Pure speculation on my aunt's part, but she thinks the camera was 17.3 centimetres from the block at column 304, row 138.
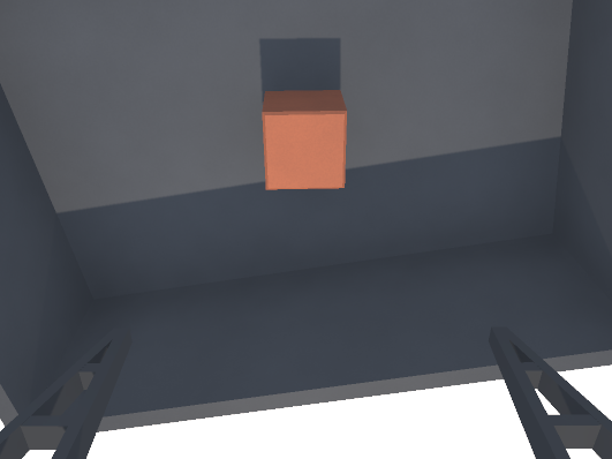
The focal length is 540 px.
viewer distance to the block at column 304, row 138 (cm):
21.4
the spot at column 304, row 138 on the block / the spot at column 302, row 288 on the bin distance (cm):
8.4
